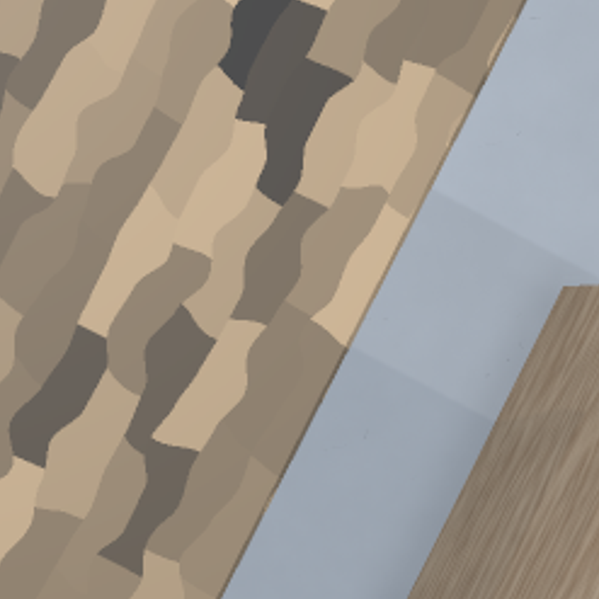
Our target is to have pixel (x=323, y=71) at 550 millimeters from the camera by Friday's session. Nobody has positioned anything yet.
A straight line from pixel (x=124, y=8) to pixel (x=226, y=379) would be 126 millimeters long.
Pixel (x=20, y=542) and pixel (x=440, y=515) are 720 millimeters apart.
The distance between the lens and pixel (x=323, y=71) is 349 millimeters.
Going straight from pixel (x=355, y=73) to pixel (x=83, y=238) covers 106 millimeters.
